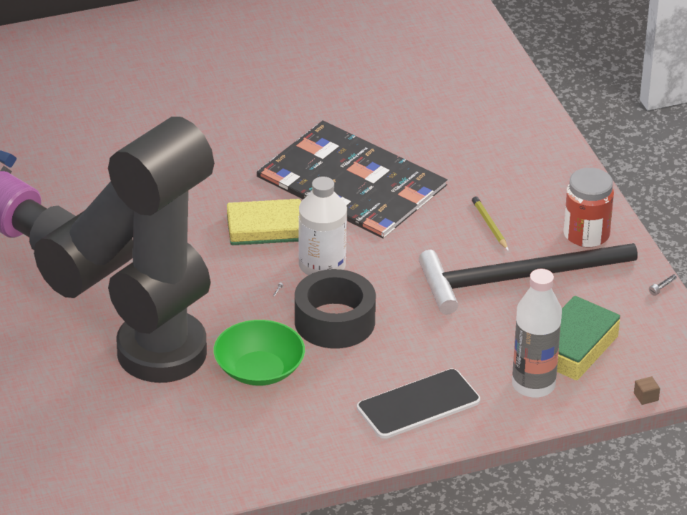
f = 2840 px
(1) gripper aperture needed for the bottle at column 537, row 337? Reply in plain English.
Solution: About 6 cm across.
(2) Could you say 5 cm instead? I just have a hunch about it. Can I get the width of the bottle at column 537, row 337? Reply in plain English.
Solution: Somewhere near 6 cm.
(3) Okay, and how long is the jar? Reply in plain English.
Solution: 11 cm or so.
